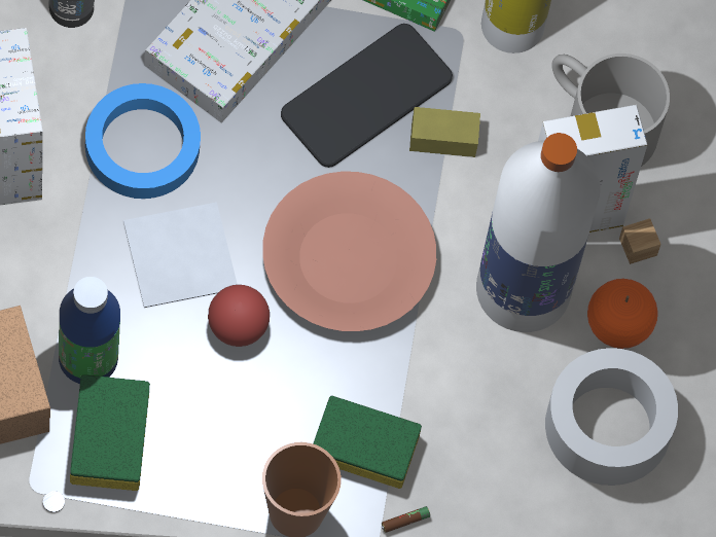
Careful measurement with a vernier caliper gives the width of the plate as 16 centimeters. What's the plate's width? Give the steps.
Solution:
Physical size = 16.0 cm (from the question)
Answer: 16.0 cm
